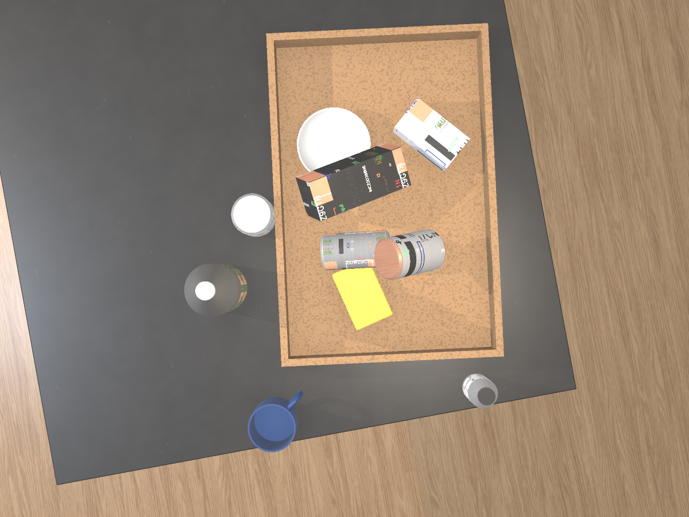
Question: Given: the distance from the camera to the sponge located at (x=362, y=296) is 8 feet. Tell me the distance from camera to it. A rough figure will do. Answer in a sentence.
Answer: That's 8 feet.

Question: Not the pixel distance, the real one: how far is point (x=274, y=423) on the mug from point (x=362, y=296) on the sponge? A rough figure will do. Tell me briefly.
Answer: Straight line: 1 foot.

